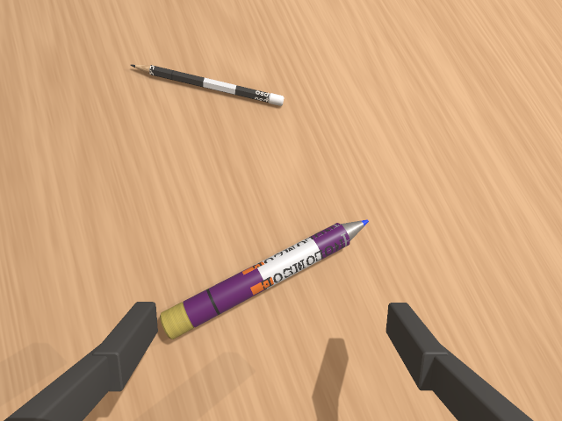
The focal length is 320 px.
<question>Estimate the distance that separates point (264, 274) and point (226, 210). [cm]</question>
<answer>about 5 centimetres</answer>
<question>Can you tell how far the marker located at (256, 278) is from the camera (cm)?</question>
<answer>about 17.7 centimetres</answer>
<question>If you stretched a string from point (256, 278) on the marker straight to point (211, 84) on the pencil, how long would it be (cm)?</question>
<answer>about 13.8 centimetres</answer>
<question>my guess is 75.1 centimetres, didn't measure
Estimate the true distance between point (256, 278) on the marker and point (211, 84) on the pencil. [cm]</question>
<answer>about 13.8 centimetres</answer>
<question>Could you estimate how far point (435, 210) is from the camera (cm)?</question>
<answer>about 22.2 centimetres</answer>
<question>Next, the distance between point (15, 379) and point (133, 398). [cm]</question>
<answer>about 6 centimetres</answer>
